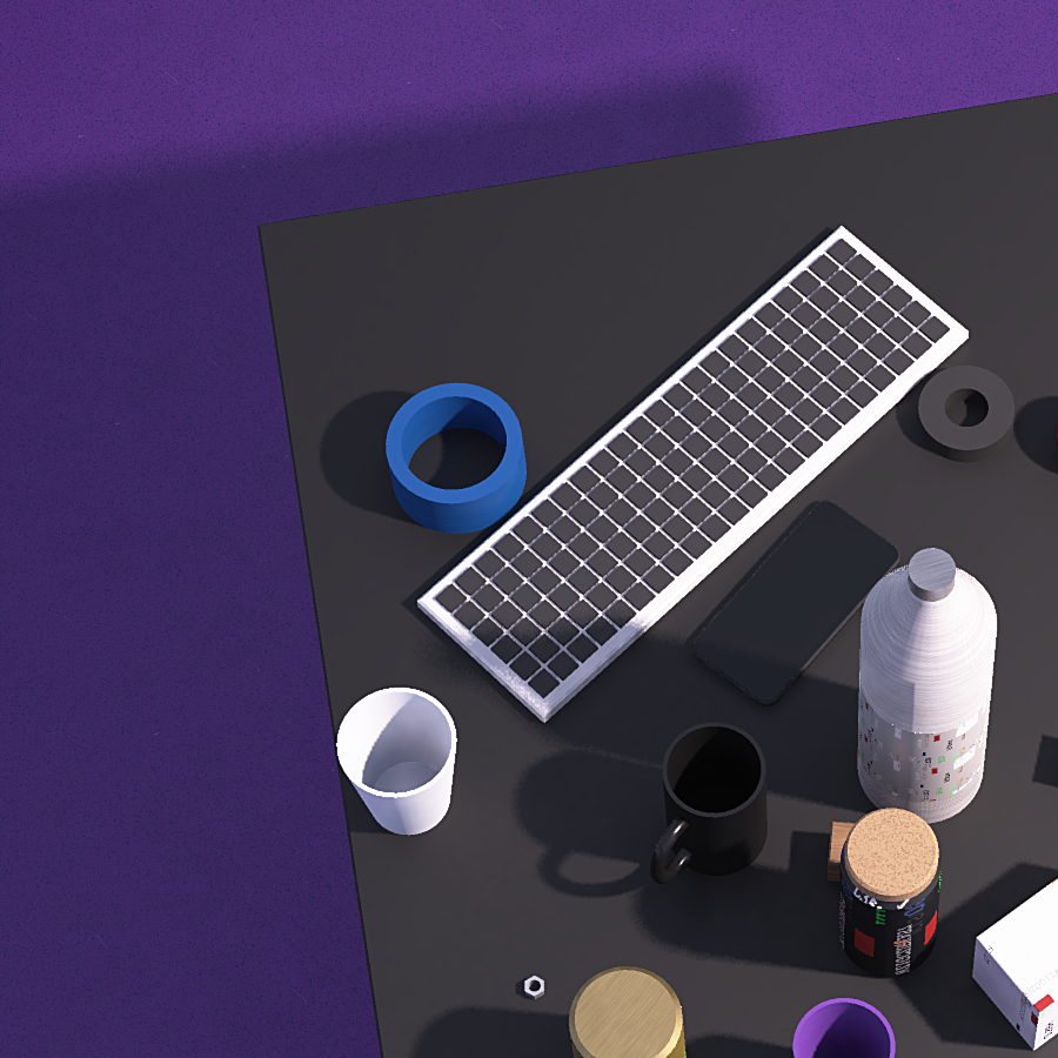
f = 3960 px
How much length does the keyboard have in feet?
1.4 ft
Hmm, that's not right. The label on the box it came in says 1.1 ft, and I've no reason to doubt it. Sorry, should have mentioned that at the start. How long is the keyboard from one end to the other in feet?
1.1 ft
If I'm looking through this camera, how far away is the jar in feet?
6.5 ft
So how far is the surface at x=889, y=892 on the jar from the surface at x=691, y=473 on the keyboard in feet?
1.1 ft
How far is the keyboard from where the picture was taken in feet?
7.3 ft
